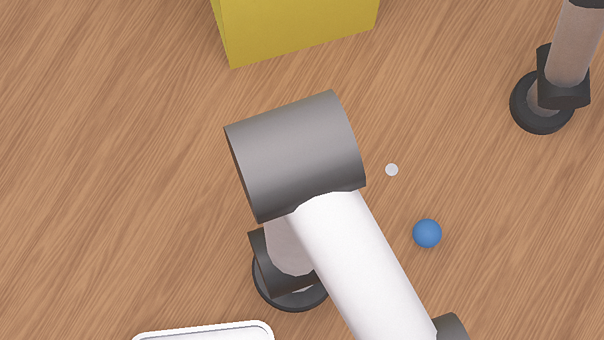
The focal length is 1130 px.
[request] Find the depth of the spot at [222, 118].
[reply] The camera is 1701 millimetres from the spot at [222, 118].
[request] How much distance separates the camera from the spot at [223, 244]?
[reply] About 1659 millimetres from the camera.
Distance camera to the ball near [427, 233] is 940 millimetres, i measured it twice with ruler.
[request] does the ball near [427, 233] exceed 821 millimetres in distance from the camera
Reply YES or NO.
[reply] YES
